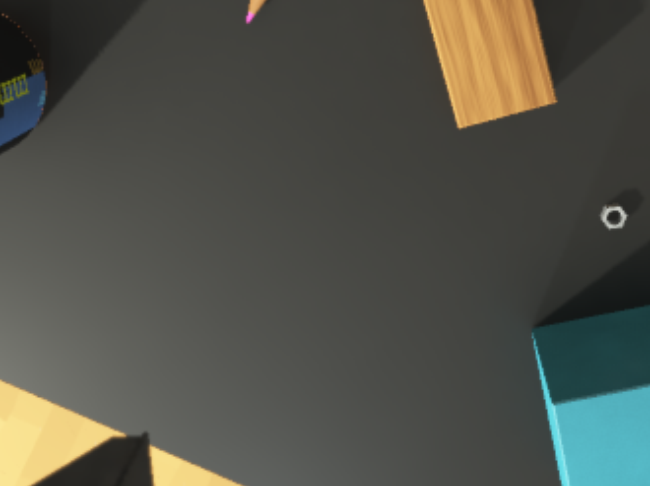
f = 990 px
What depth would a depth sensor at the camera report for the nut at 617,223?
approximately 0.425 m
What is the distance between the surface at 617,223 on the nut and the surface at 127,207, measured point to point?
approximately 0.216 m
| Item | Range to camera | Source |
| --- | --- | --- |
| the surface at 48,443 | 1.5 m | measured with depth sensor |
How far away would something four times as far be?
6 m
